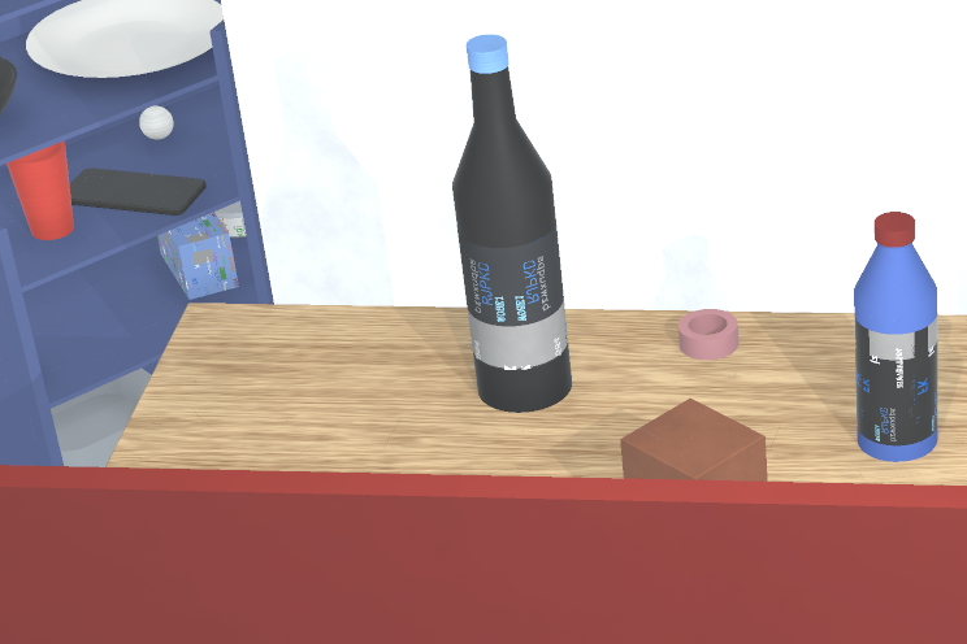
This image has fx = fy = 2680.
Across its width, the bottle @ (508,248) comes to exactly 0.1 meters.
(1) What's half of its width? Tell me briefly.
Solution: That would be 0.05 meters.
